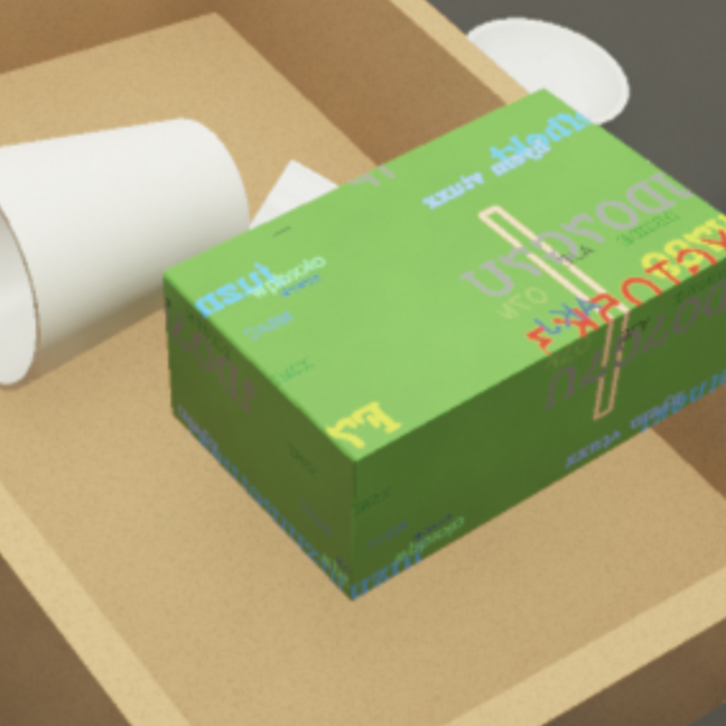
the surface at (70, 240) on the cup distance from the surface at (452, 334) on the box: 13.7cm
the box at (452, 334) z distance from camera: 57.8cm
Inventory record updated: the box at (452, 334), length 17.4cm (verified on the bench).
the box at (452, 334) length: 17.4cm
